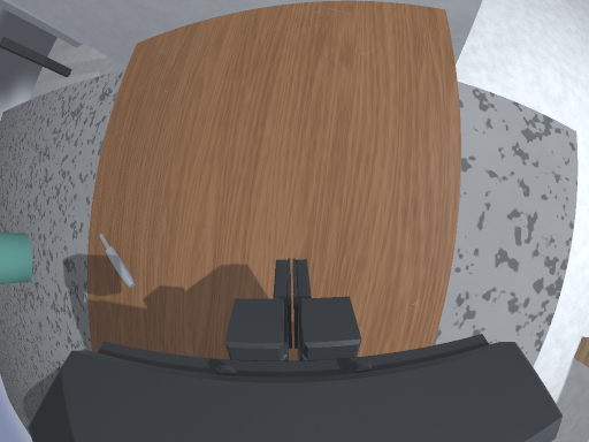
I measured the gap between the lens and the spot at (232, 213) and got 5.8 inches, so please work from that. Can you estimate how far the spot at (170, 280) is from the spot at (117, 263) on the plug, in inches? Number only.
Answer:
2
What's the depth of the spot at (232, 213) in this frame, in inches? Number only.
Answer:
5.8
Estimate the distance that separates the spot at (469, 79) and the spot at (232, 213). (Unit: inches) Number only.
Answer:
47.2
